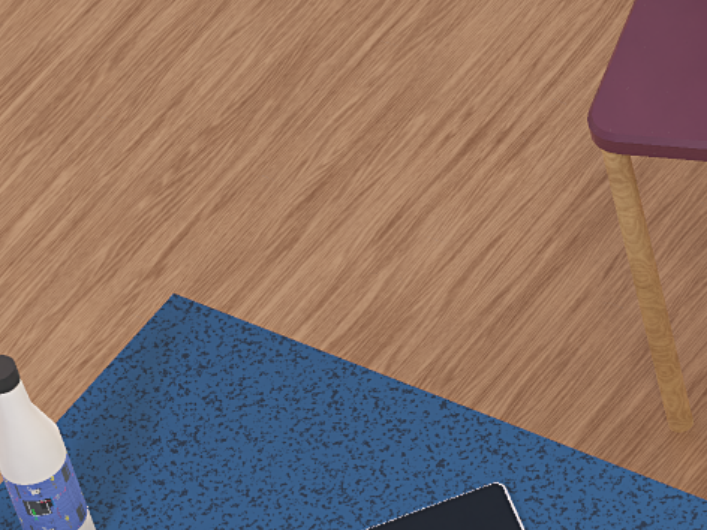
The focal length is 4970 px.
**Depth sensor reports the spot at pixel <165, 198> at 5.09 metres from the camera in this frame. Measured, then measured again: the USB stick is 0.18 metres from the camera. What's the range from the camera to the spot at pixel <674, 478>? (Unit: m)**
4.67 metres

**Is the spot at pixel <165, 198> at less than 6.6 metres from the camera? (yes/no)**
yes

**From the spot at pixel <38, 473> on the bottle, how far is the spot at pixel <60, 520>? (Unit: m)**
0.05 metres

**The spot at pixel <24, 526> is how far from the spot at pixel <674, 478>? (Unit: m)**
1.08 metres

